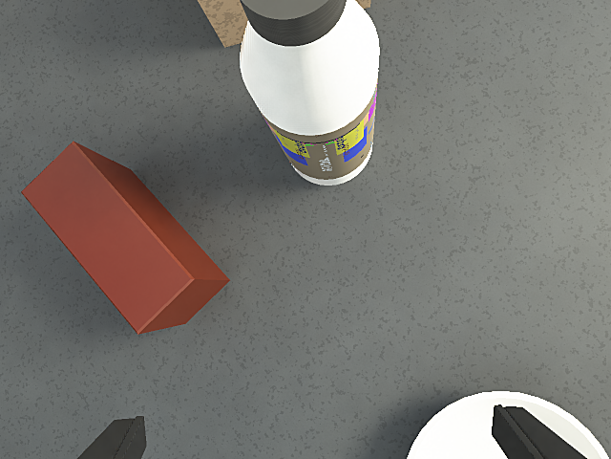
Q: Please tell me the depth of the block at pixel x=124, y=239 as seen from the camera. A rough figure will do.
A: About 21 cm.
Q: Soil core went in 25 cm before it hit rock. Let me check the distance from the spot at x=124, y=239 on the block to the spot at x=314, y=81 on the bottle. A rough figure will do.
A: About 12 cm.
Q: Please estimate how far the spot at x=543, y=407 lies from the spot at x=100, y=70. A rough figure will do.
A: About 32 cm.
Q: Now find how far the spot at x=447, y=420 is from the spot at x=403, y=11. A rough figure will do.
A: About 23 cm.
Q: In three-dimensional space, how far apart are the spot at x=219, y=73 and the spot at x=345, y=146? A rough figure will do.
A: About 12 cm.
